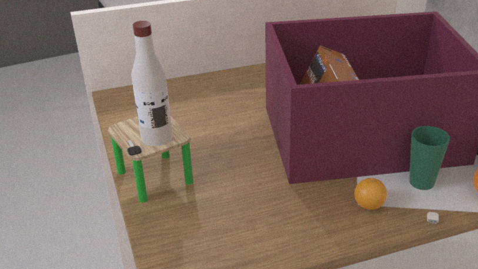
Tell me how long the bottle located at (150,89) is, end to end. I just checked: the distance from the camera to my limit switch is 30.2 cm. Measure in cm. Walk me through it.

Depth ≈ 107.9 cm
Endpoints: (141, 21), (157, 145)
Apparent size = √((157 - 141)² + (145 - 21)²) = 125 px
Focal length ≈ 600 px
Physical size = depth · apparent size / focal length = 107.9 · 125 / 600 = 22.5 cm
